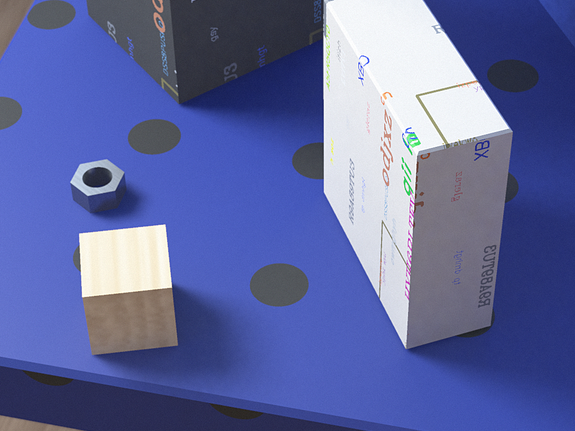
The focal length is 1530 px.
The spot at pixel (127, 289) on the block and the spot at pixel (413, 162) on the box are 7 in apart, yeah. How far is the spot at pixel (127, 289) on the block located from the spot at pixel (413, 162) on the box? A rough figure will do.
7 in

